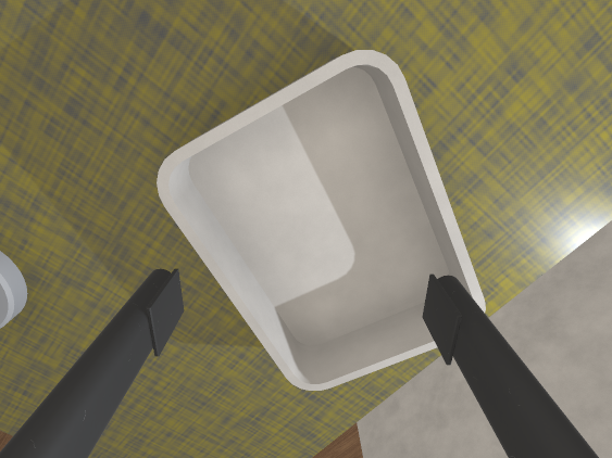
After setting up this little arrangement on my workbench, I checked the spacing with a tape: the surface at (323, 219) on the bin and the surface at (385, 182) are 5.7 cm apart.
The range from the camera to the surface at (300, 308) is 33 cm.
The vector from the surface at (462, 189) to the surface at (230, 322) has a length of 23.6 cm.
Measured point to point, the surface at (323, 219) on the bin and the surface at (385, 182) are 5.7 cm apart.
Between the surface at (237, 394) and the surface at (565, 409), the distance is 50.5 cm.
